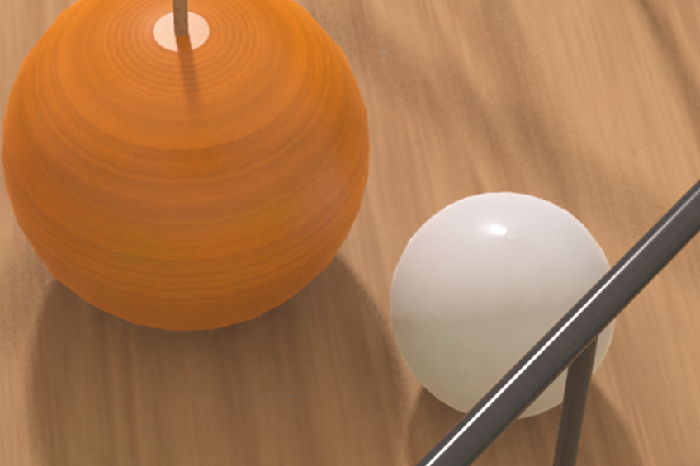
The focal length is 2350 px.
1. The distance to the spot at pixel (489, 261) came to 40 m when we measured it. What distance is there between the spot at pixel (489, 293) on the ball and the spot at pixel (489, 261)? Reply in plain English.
Roughly 0.6 cm.
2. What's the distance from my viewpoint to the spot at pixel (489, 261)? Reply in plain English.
I think there's been a mix-up: it looks like 39.5 cm, not 40 m.
